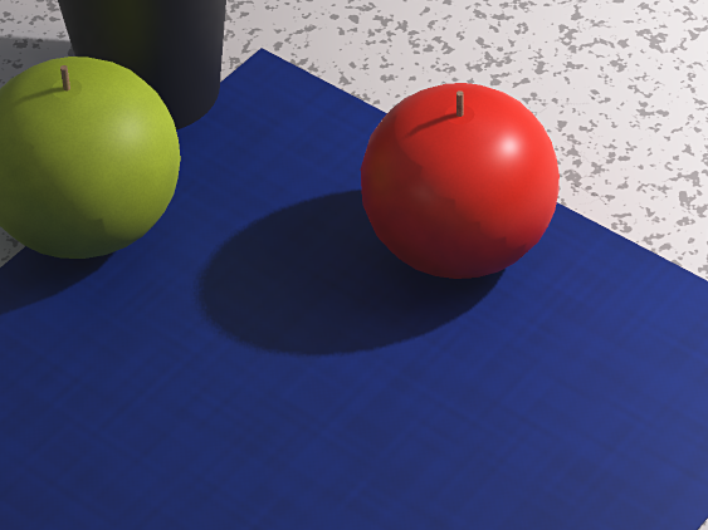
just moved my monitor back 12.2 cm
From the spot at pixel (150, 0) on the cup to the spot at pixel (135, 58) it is 3.2 cm.
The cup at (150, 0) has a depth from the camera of 93.9 cm.
